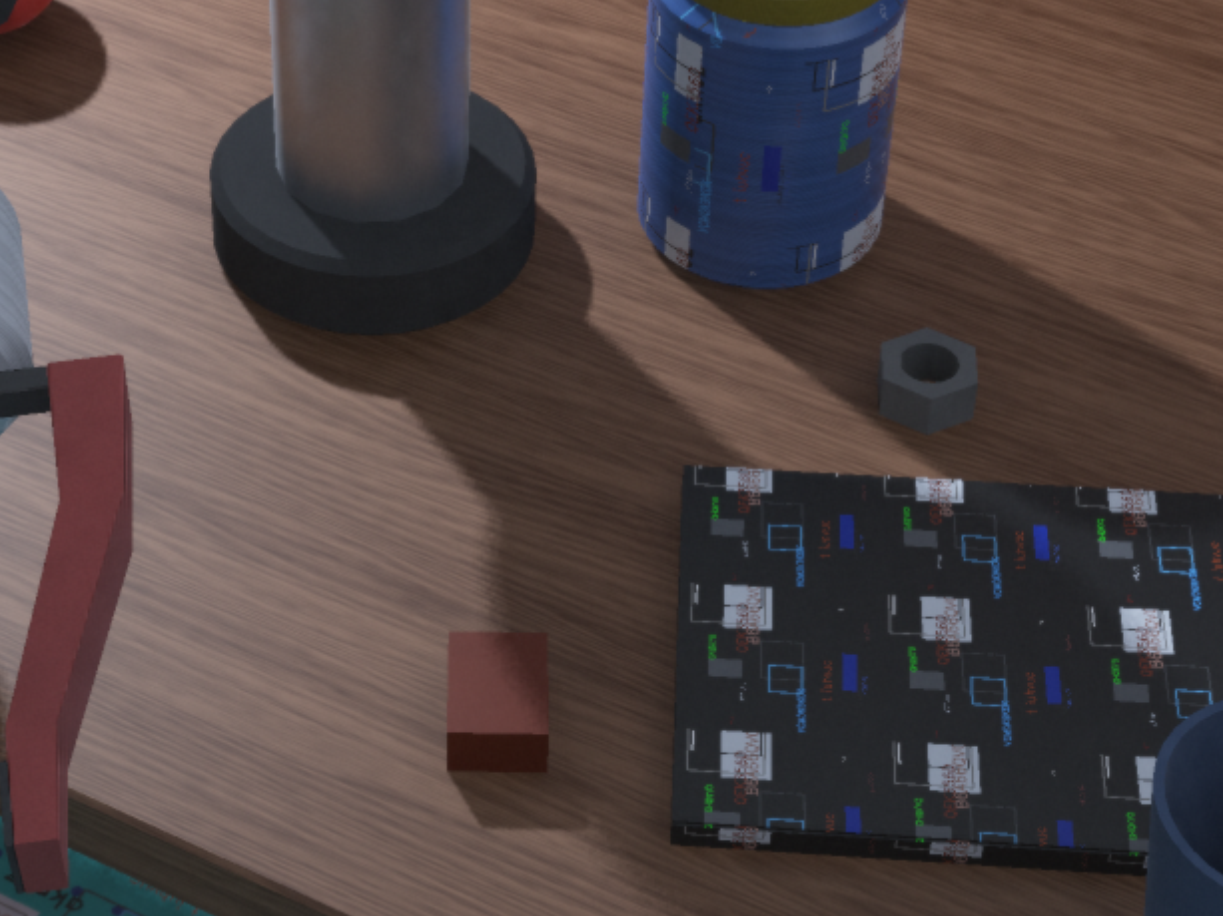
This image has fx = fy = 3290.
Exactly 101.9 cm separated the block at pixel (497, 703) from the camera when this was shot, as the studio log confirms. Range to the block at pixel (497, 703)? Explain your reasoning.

Distance: about 101.9 cm, as given
No estimate is needed, so the answer is 101.9 cm.
